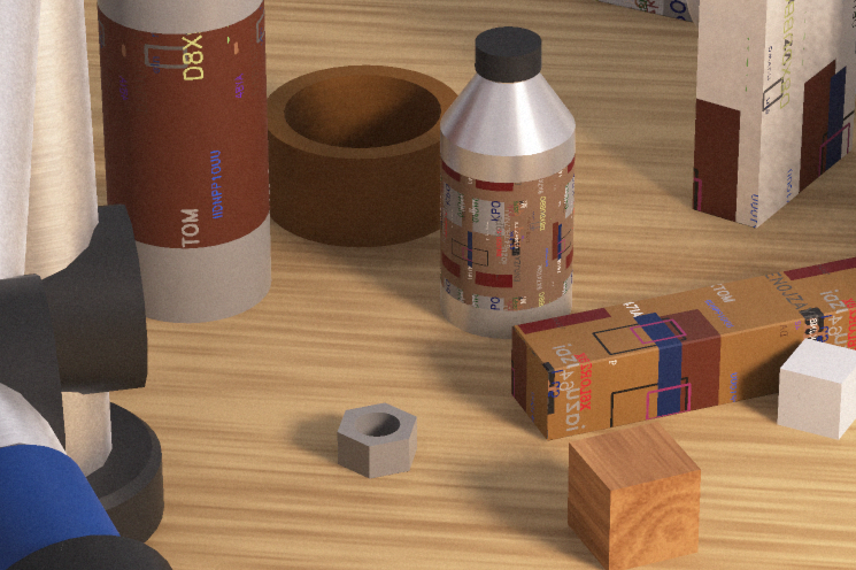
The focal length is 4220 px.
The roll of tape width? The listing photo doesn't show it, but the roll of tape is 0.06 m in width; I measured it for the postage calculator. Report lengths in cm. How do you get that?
Actual size = 6.0 cm (given)
There's nothing to calculate: the width is 6.0 cm.
